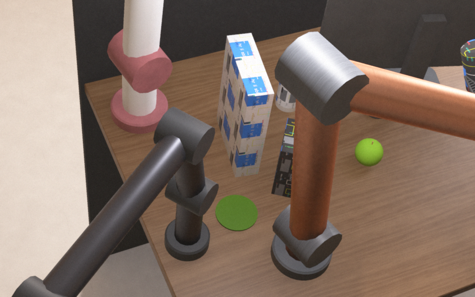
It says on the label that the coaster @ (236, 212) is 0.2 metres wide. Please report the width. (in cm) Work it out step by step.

Physical size ≈ 20.0 cm (given)
So the width is 20.0 cm.
